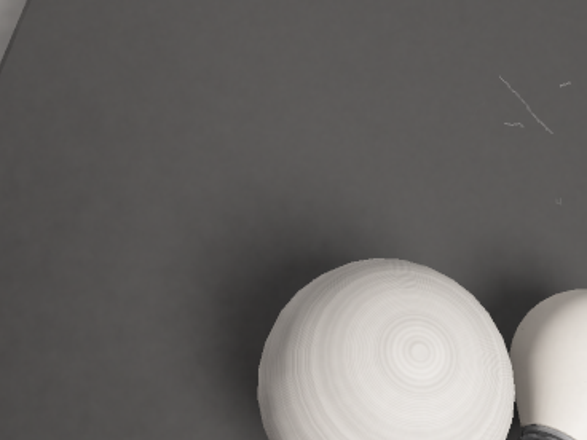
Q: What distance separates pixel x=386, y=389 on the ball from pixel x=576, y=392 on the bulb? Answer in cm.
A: 5.6 centimetres
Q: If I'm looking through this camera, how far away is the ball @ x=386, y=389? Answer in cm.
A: 16.7 centimetres
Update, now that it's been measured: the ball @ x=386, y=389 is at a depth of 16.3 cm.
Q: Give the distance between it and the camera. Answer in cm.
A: 16.3 centimetres
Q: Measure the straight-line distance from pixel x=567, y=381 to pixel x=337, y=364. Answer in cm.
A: 6 centimetres
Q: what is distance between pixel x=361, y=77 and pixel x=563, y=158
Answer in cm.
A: 6.5 centimetres
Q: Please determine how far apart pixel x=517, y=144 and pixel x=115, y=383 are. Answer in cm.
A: 13.3 centimetres
